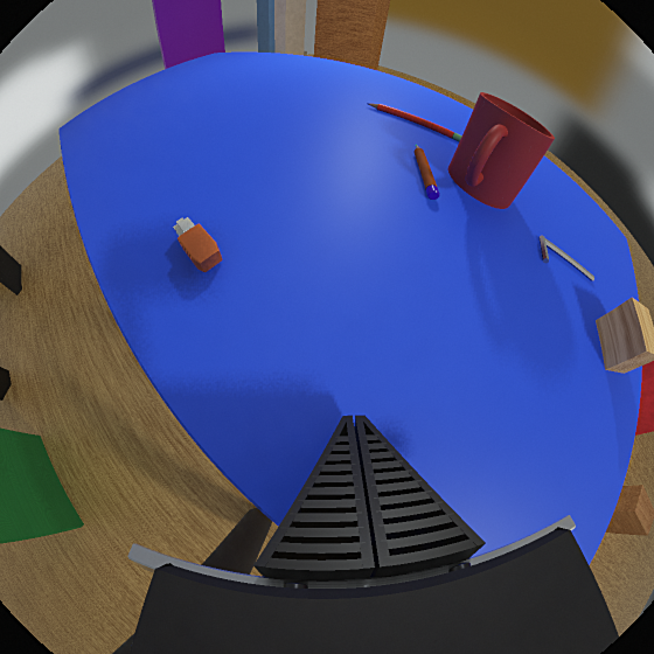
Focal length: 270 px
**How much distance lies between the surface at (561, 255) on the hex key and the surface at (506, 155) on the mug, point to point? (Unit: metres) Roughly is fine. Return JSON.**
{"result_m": 0.11}

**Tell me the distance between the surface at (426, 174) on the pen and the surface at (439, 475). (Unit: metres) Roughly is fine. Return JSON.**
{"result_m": 0.21}

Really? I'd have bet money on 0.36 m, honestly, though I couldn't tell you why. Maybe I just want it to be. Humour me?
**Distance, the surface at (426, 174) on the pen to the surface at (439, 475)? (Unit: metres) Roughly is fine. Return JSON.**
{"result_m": 0.21}

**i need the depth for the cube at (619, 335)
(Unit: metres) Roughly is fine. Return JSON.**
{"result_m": 0.12}

